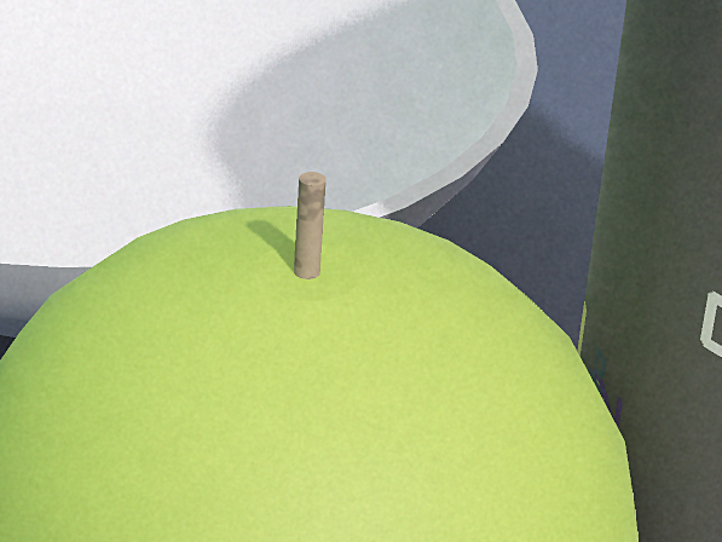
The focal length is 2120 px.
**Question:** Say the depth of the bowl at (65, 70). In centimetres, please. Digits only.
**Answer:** 35.7

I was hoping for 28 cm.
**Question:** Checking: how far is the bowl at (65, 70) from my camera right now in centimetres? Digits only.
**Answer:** 35.7

